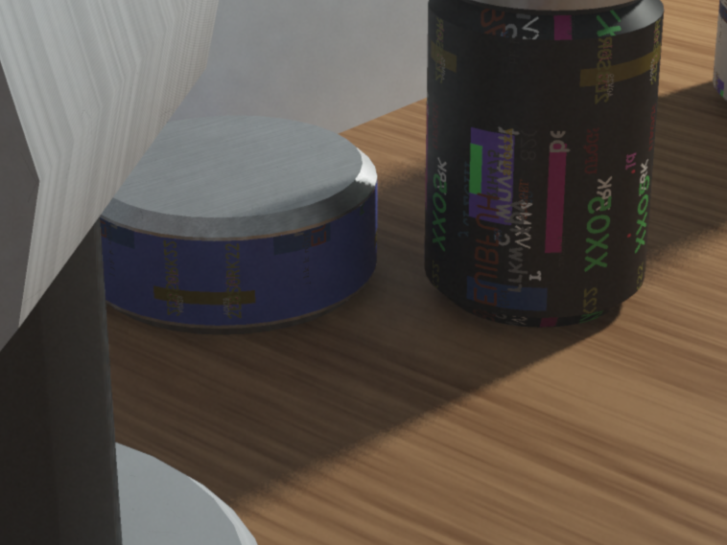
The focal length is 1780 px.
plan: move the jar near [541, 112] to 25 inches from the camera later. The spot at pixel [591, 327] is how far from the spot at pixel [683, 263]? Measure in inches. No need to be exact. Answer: 2 inches.
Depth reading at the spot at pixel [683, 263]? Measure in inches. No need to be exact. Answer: 21 inches.
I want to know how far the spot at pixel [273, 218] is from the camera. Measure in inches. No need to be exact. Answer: 19 inches.
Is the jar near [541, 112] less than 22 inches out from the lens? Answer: Yes.
